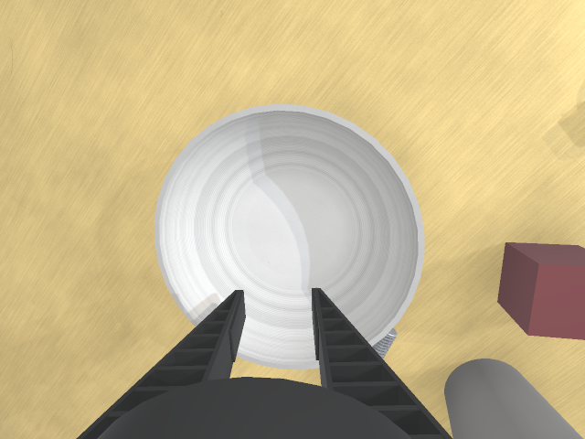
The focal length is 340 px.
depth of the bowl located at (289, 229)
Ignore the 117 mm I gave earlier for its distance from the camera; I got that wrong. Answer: 210 mm
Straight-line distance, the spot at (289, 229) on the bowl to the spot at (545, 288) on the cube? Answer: 133 mm
